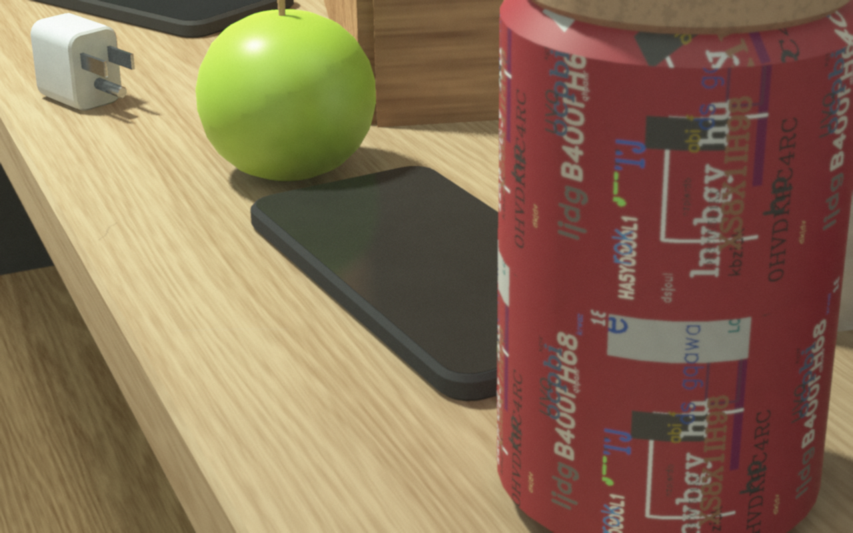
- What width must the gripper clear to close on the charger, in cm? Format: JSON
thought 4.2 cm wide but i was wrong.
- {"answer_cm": 3.7}
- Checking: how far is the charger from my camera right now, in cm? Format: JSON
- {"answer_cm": 62.4}
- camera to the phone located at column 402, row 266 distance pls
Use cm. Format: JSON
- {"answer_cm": 47.8}
